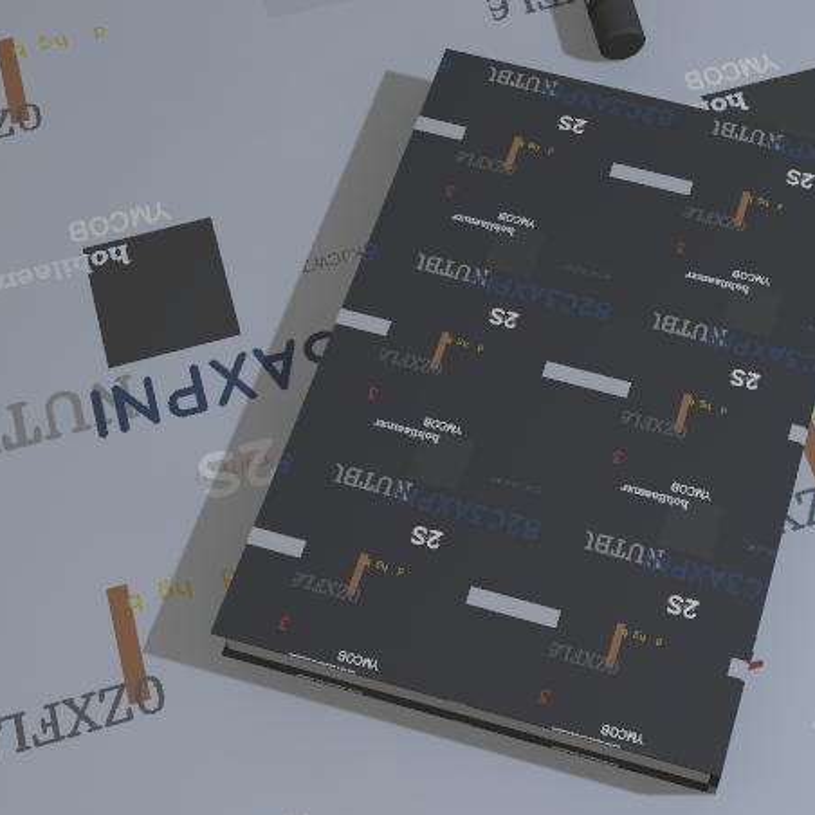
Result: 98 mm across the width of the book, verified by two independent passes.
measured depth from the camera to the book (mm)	345
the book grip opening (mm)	98
